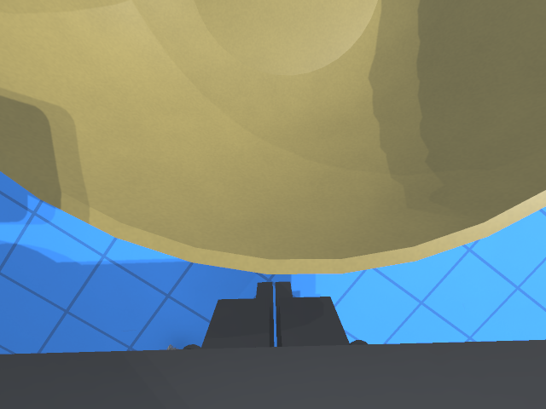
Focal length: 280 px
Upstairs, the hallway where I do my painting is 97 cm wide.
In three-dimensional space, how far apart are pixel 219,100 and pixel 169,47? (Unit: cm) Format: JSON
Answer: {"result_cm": 2.3}
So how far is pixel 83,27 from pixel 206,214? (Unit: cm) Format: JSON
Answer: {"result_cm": 6.4}
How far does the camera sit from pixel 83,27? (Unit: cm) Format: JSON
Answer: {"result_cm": 7.8}
